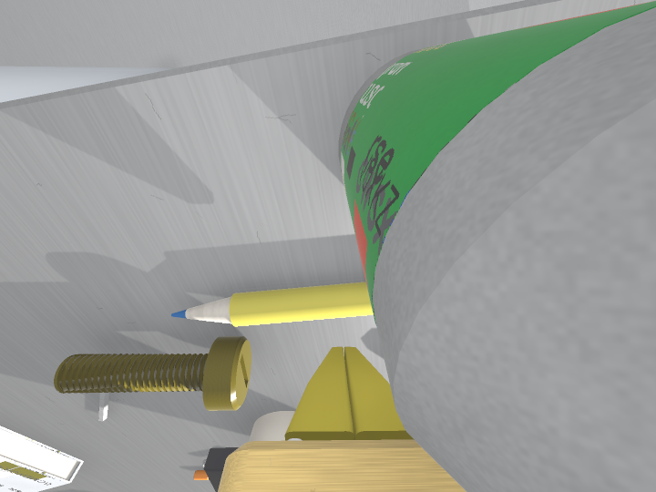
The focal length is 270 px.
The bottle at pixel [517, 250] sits 19 mm from the camera.
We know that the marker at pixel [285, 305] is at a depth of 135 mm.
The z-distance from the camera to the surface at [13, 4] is 733 mm.
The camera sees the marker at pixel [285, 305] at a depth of 135 mm.
